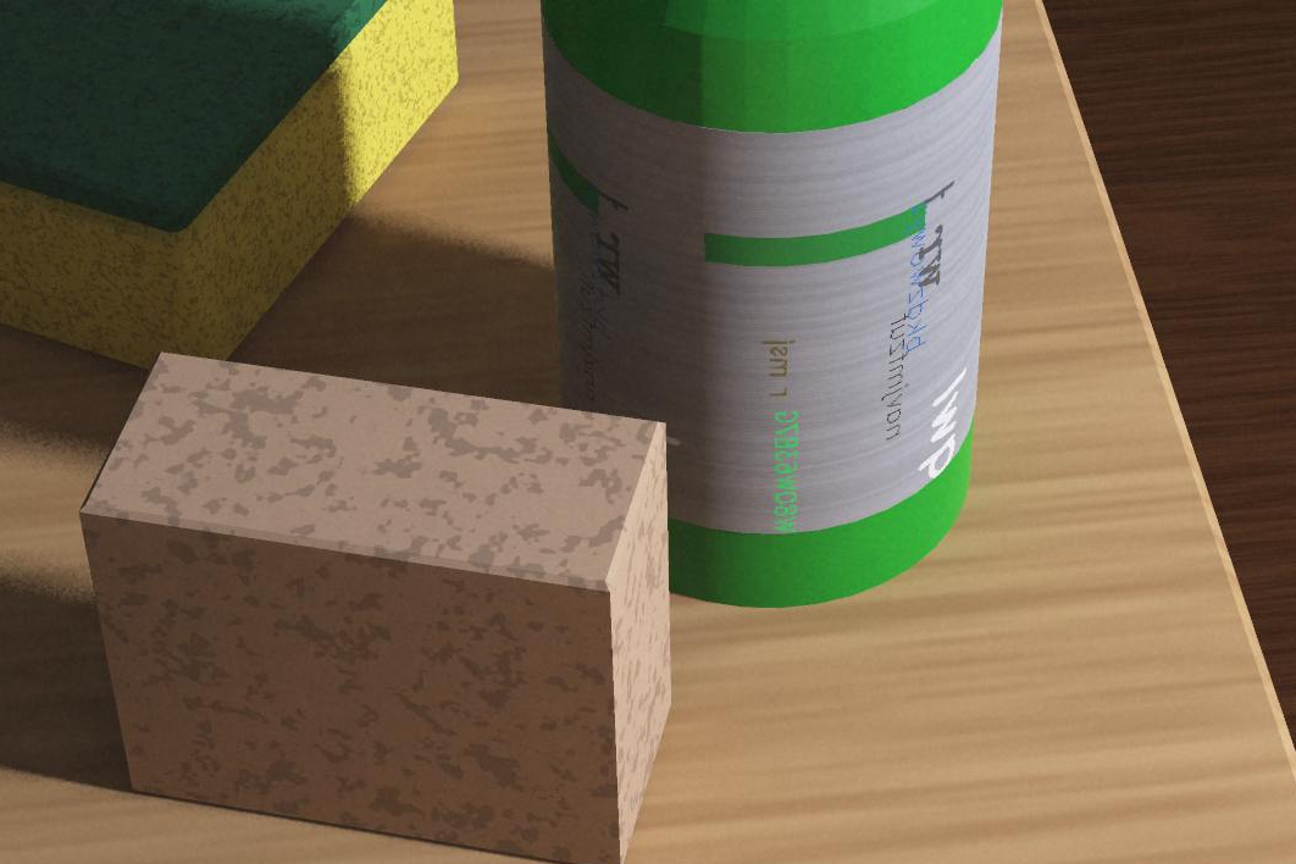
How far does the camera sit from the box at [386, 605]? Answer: Around 41.7 centimeters
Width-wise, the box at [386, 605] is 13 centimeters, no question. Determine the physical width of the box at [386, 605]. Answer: 13 centimeters
